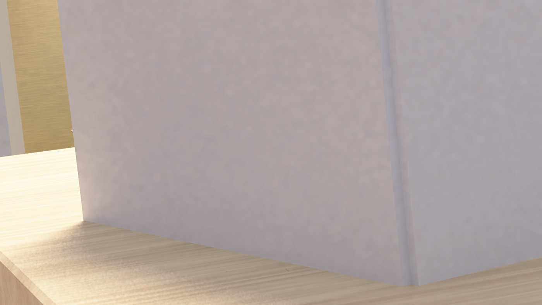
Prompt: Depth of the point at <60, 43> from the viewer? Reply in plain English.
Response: Seen from the camera, the point at <60, 43> lies at a depth of 3280 mm.

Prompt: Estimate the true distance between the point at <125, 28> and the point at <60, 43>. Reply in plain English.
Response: The Euclidean distance from the point at <125, 28> to the point at <60, 43> measures 2744 mm.

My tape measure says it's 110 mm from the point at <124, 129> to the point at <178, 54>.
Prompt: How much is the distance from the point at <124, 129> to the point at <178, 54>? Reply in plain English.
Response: As the crow flies, the point at <124, 129> to the point at <178, 54> is 110 mm.

